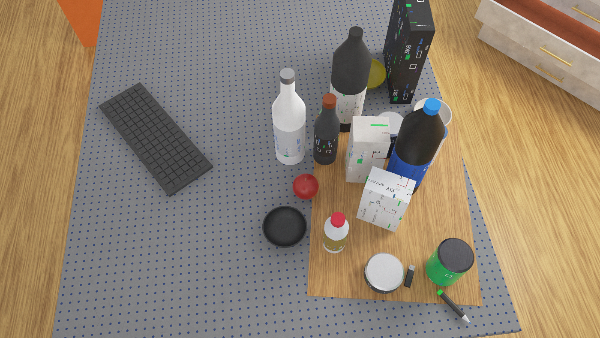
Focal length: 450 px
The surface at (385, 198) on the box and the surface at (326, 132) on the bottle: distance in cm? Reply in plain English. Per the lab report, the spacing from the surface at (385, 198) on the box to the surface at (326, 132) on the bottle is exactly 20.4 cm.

The answer is 20.4 cm.

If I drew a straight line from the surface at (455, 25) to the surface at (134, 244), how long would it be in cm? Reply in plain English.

It comes to 226.7 cm.

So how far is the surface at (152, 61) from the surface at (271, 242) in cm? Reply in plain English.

67.9 cm

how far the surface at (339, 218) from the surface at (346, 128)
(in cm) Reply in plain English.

I get 33.5 cm.

